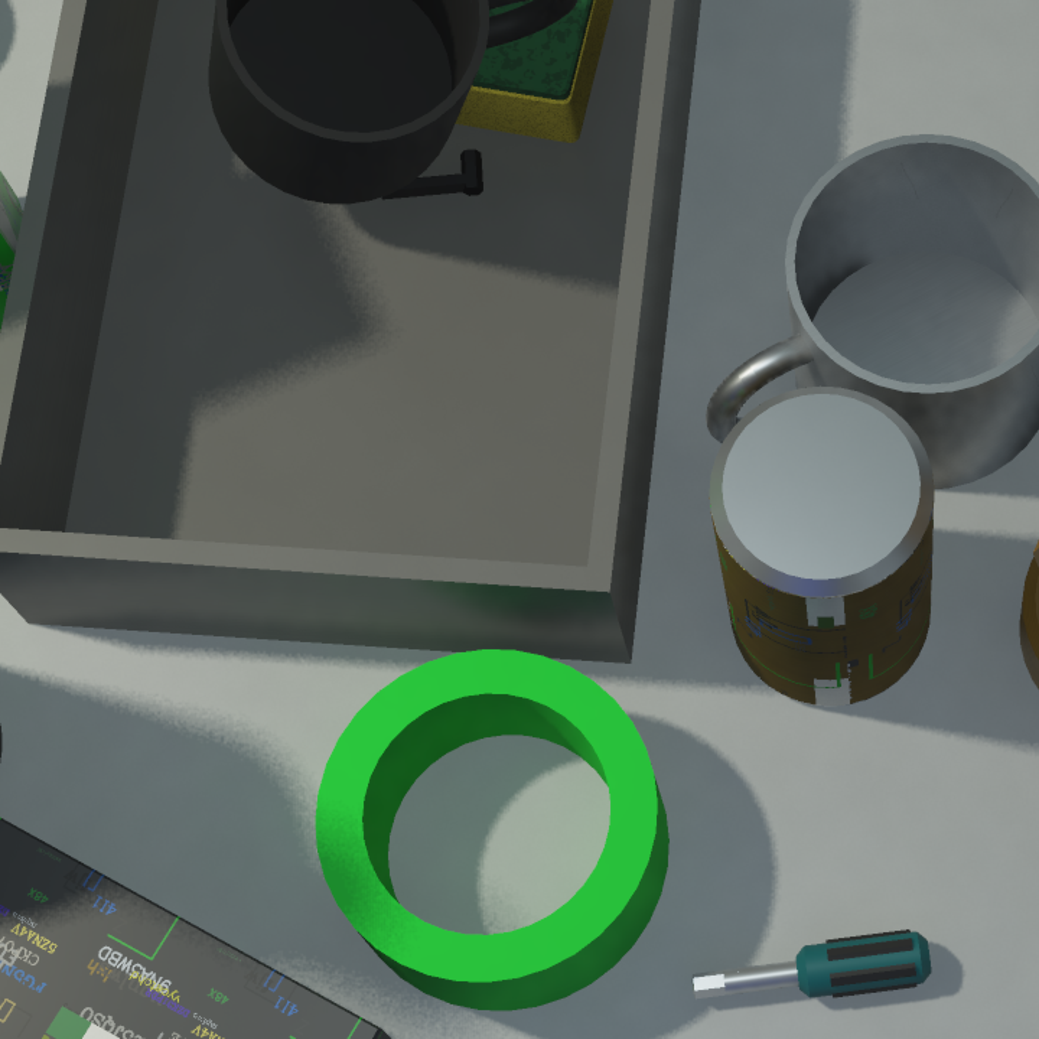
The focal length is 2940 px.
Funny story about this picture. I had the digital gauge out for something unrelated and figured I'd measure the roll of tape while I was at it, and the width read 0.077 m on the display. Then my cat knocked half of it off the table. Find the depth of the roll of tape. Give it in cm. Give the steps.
Physical size ≈ 7.7 cm (your figure)
Edge pixels: (341, 907), (647, 754)
Size in pixels = sqrt((647 - 341)^2 + (907 - 754)^2) = 342 px
Distance = focal length * physical size / size in pixels = 2940 * 7.7 / 342 = 66.2 cm
